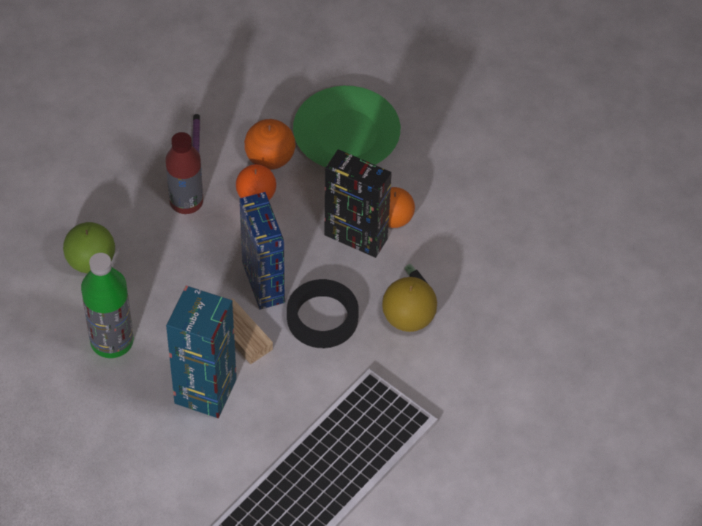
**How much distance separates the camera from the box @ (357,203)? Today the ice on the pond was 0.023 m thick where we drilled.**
It's about 3.01 m away.

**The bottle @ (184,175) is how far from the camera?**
Close to 3.06 m.

